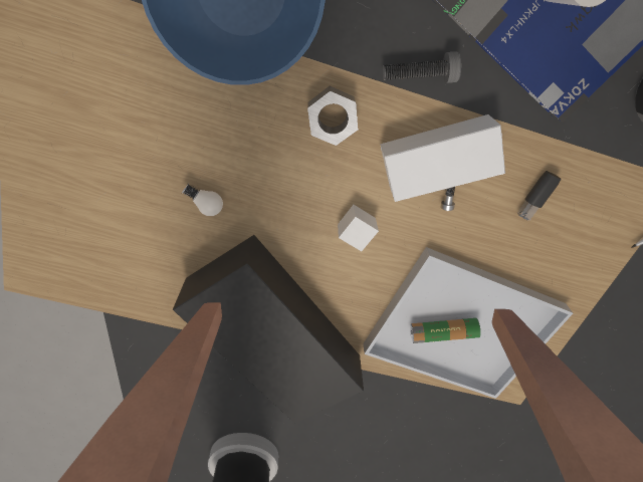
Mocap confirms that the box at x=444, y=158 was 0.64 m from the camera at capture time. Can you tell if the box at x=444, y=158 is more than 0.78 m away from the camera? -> nope
